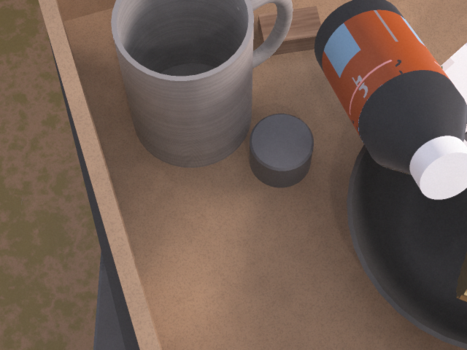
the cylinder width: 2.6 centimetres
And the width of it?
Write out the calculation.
Real size ≈ 2.6 cm (given)
No estimate is needed, so the answer is 2.6 cm.
